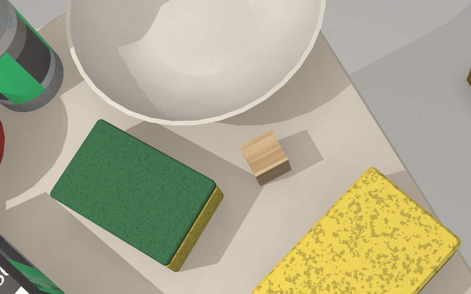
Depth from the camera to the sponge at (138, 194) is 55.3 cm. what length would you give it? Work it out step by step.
Depth = 55.3 cm (given)
Edge pixels: (75, 154), (202, 231)
Size in the image = √((202 − 75)² + (231 − 154)²) = 149 px
Focal length ≈ 710 px
True size = depth × size in the image / focal length = 55.3 × 149 / 710 = 11.6 cm
